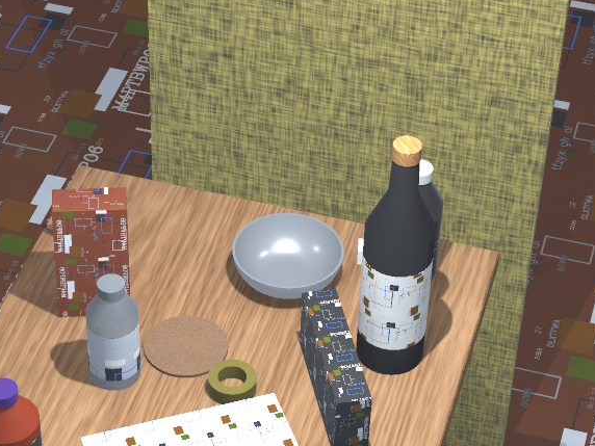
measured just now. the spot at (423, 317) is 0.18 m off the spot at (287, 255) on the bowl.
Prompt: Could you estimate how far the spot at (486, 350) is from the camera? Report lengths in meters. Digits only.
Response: 2.21

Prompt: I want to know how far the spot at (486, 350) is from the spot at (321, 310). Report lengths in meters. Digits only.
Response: 0.59

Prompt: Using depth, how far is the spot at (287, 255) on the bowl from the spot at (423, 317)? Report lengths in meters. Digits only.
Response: 0.18

